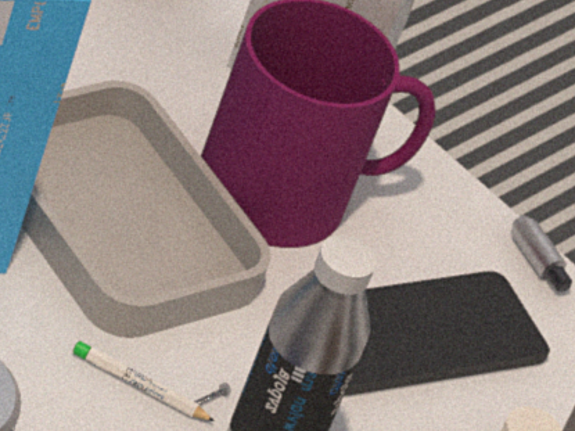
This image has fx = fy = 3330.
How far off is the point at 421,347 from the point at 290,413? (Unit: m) 0.16 metres
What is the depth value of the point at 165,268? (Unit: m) 1.89 metres
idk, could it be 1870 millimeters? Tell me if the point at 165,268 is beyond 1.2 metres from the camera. yes
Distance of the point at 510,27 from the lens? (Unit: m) 3.6 metres
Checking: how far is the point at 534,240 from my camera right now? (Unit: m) 1.98 metres
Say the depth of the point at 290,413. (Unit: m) 1.76 metres
